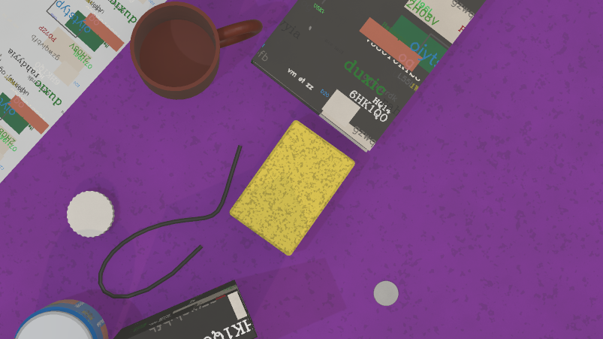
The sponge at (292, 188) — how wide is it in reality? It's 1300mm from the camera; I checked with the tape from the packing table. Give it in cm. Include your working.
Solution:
Depth = 130.0 cm (given)
Opposite edges: (261, 165), (322, 209)
Apparent span = sqrt((322 - 261)^2 + (209 - 165)^2) = 75 px
Focal length: about 1680 px
Real span = depth * apparent span / focal length = 130.0 * 75 / 1680 = 5.8 cm
